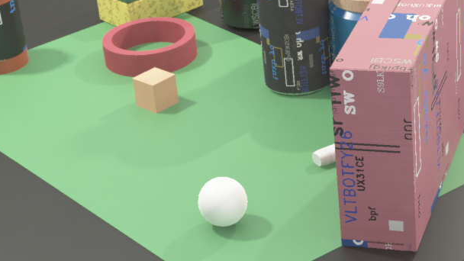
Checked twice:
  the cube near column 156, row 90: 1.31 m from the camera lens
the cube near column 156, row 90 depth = 1.31 m.
